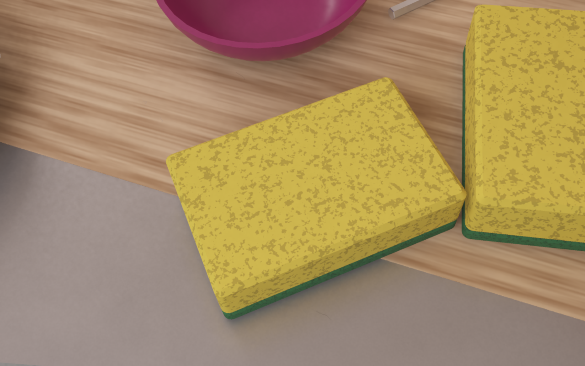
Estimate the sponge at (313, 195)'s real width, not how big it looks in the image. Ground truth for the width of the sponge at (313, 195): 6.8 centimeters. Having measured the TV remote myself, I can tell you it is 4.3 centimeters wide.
6.8 centimeters
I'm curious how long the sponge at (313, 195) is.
Around 9.8 centimeters
